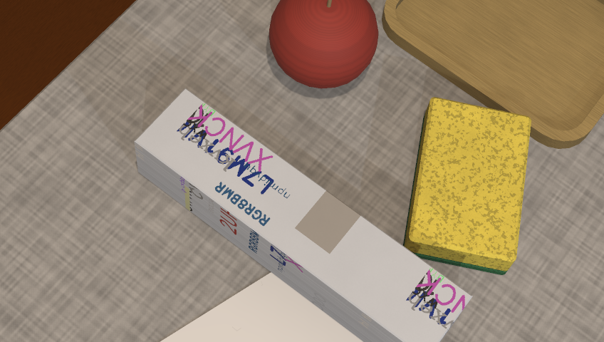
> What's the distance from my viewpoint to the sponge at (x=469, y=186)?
It's about 64.2 cm away.
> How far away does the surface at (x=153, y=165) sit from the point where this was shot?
Roughly 62.8 cm from the viewpoint.
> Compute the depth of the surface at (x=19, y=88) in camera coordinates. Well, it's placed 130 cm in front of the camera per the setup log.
According to the information above, 130 cm.
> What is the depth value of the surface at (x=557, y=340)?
Depth: 58.5 cm.
